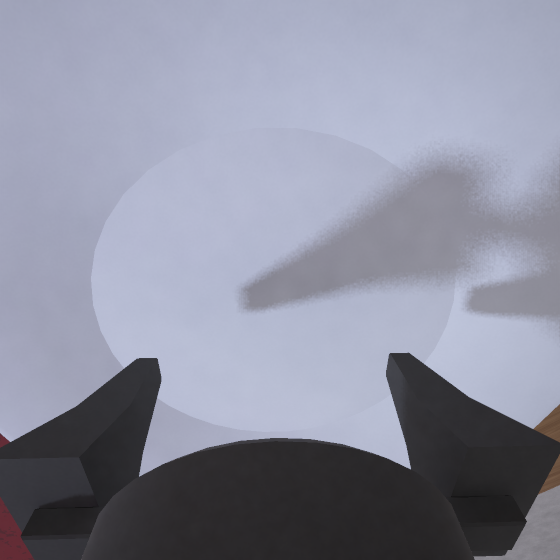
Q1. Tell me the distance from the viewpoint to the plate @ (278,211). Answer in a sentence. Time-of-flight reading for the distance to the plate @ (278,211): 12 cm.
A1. Measured from the camera, the plate @ (278,211) is 12 cm away.

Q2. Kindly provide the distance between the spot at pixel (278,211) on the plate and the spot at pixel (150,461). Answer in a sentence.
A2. The straight-line distance between the spot at pixel (278,211) on the plate and the spot at pixel (150,461) is 12.7 cm.

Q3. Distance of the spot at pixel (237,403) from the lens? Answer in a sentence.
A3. The range from the camera to the spot at pixel (237,403) is 16.4 cm.

